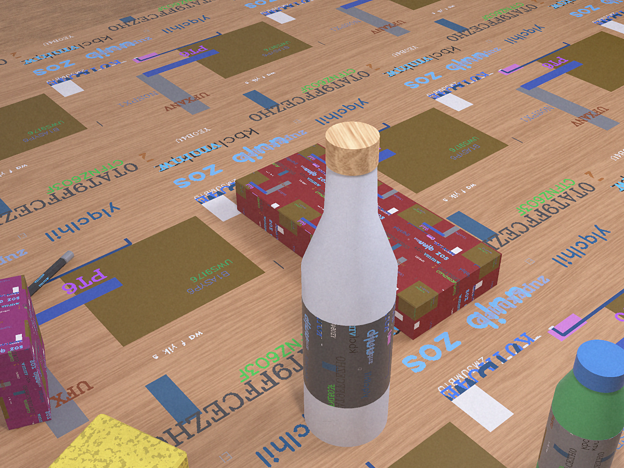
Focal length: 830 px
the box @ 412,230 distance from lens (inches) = 28.1
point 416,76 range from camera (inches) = 40.2
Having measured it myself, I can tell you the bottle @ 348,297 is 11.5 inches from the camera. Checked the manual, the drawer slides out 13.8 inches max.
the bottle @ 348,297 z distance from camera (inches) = 11.5
